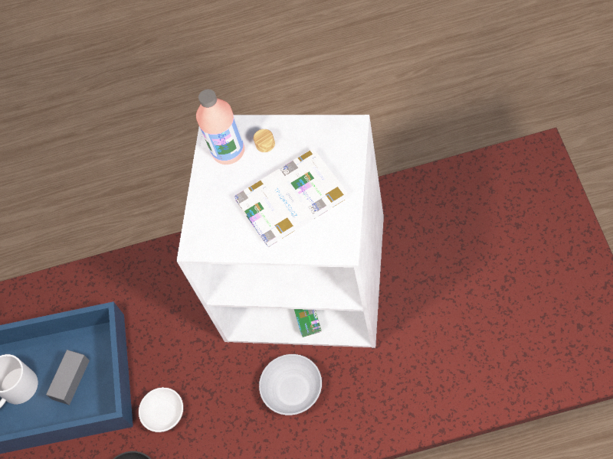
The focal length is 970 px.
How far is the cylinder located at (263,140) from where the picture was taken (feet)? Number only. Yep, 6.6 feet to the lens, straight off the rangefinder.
6.6

